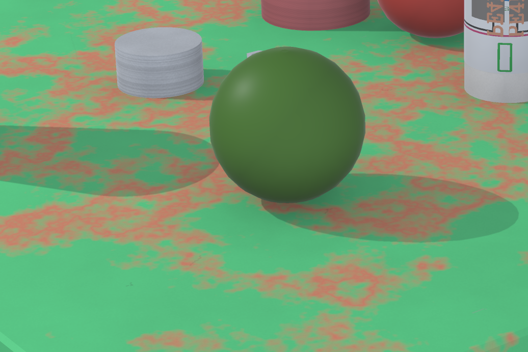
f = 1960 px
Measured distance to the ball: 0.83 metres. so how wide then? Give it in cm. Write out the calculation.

Distance from the camera = 83.0 cm (from the question)
Edge pixels: (209, 125), (365, 125)
Apparent size = 365 − 209 = 156 px
Actual size = distance from the camera × apparent size / focal length = 83.0 × 156 / 1960 = 6.6 cm
